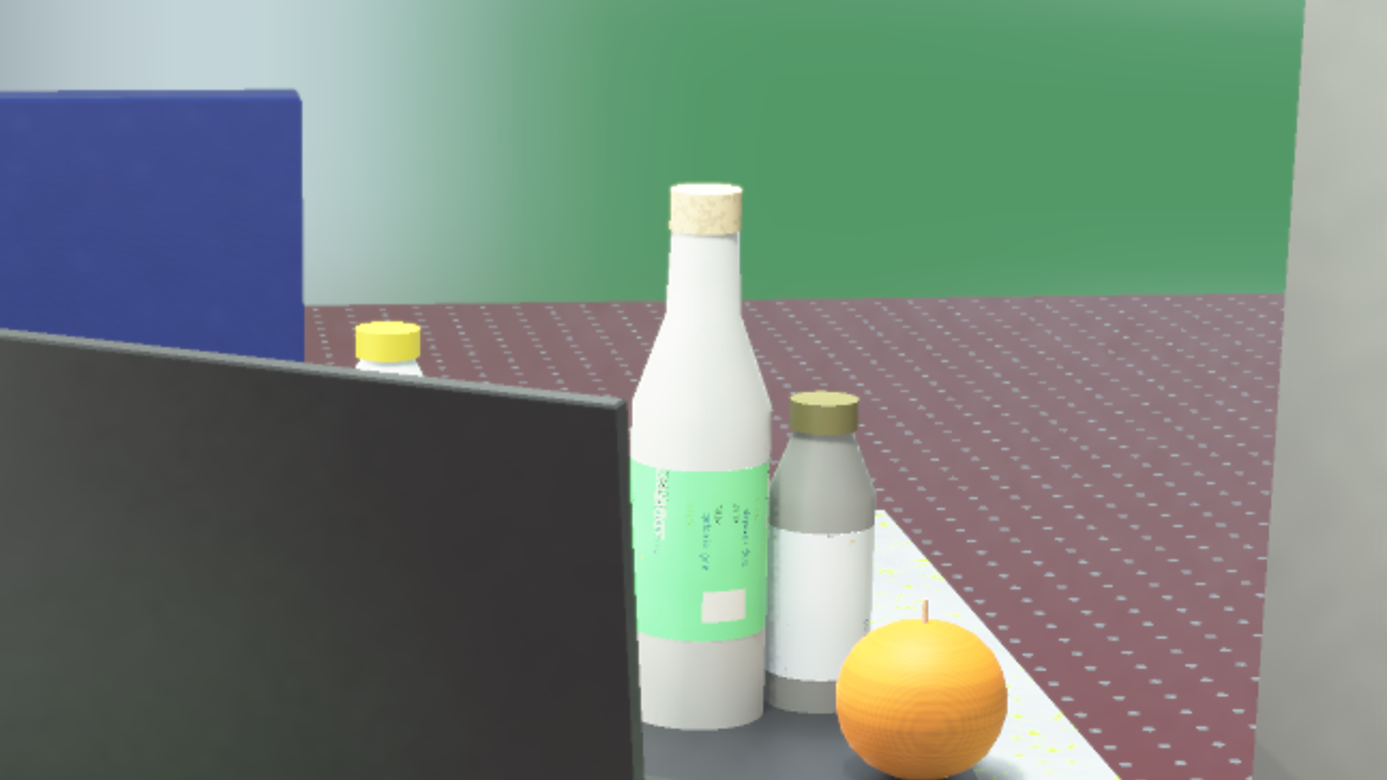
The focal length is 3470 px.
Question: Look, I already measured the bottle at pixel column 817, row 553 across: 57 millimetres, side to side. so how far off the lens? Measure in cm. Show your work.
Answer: Real size ≈ 5.7 cm, as given
Opposite edges: (767, 551), (872, 554)
Size in pixels = sqrt((872 - 767)^2 + (554 - 551)^2) = 105 px
Depth = focal length * real size / size in pixels = 3470 * 5.7 / 105 = 188.4 cm
